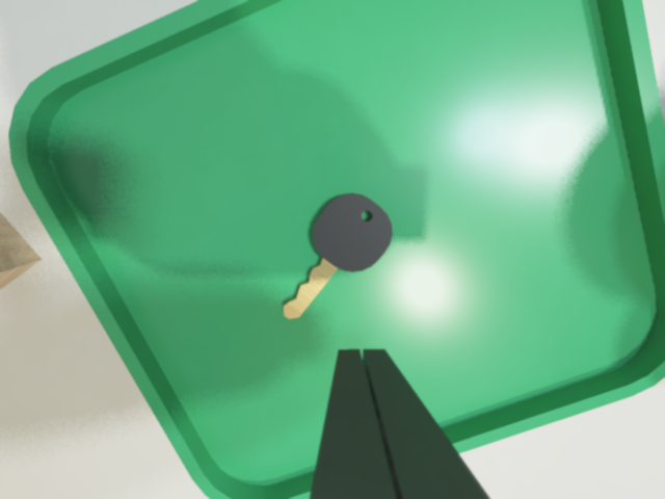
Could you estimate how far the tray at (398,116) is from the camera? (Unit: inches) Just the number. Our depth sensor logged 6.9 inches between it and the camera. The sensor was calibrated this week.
6.9
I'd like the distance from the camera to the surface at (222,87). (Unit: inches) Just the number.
6.8
